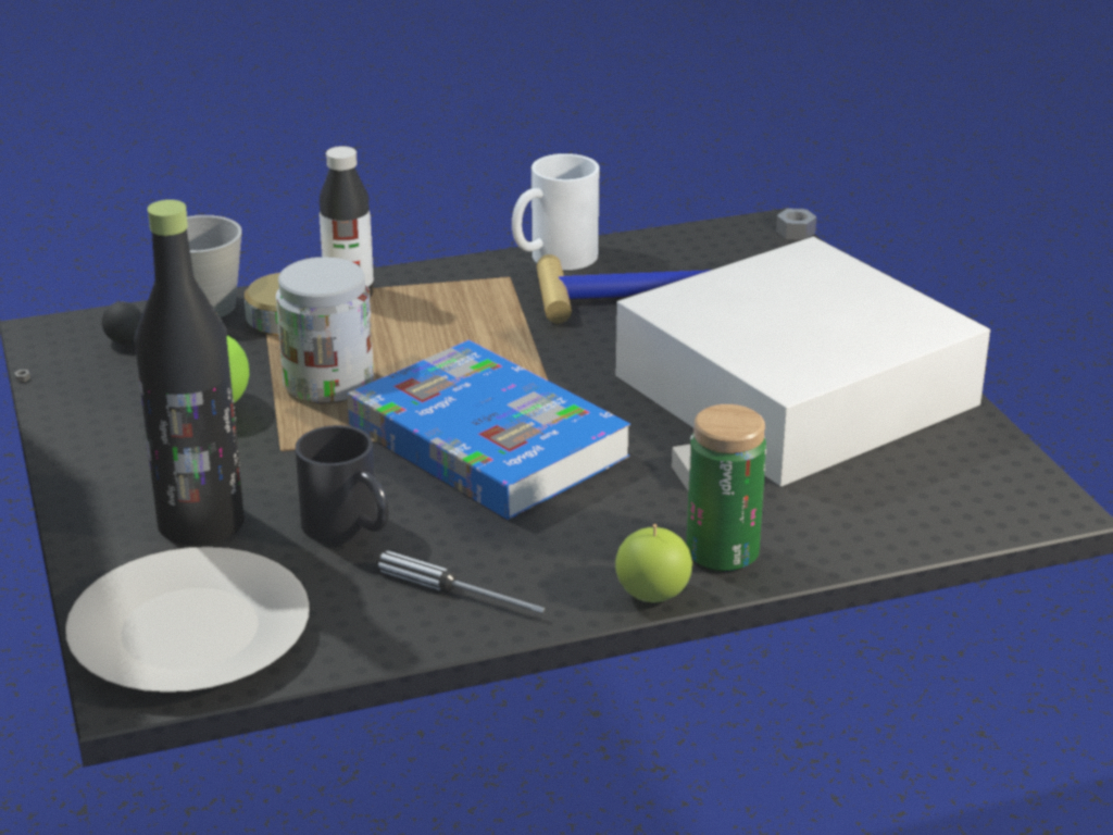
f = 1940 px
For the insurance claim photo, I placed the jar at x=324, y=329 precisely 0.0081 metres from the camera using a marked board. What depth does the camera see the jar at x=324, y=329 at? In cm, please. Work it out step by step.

0.0081 metres can't be right, so I'll go by the picture.
Real size ≈ 14.1 cm
Opposite edges: (320, 257), (329, 404)
Apparent size = √((329 - 320)² + (404 - 257)²) = 147 px
Distance from the camera = focal length · real size / apparent size = 1940 · 14.1 / 147 = 186.1 cm
